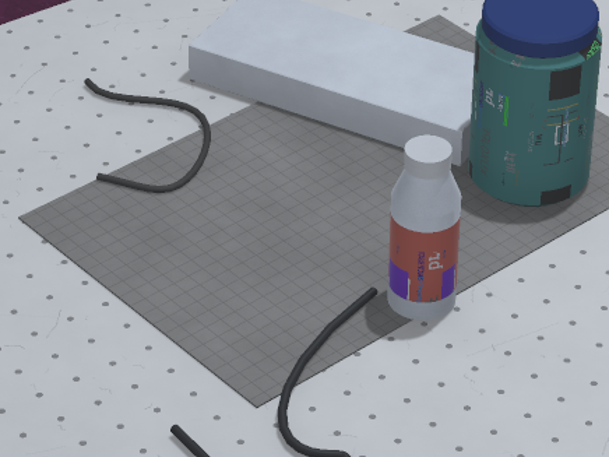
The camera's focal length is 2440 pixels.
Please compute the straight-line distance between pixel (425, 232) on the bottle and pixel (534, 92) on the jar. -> 0.14 m.
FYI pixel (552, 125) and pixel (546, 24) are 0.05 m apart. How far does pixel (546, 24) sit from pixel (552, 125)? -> 0.05 m.
